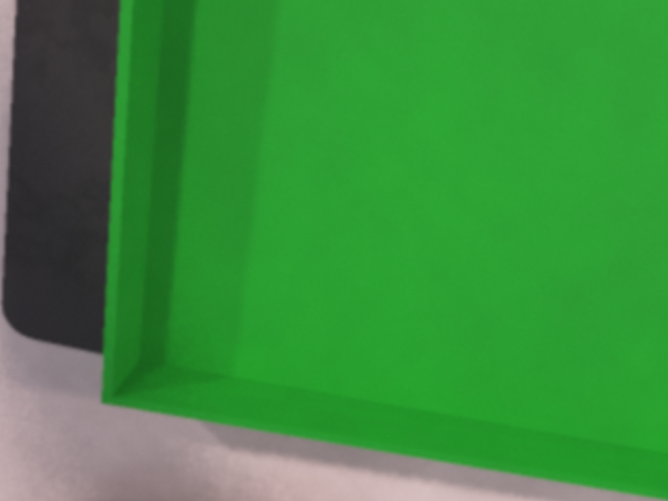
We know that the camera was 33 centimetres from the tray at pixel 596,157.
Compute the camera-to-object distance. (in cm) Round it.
33 centimetres

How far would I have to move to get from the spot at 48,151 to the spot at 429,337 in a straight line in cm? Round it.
~17 centimetres

